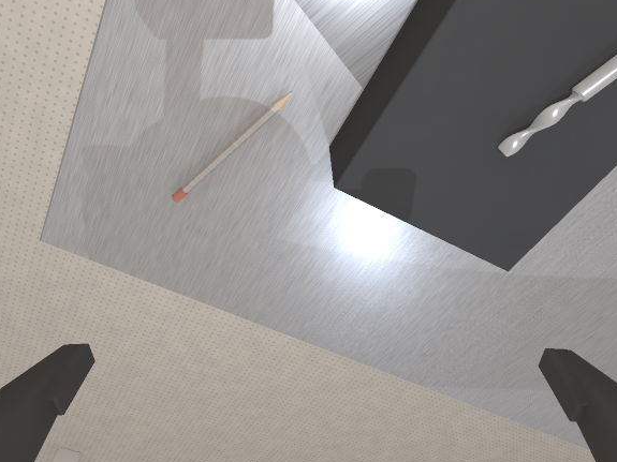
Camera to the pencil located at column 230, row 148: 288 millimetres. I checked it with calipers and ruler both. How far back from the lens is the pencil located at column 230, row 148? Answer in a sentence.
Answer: That's 288 millimetres.
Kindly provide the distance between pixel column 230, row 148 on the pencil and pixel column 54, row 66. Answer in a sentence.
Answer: I get 1079 millimetres.
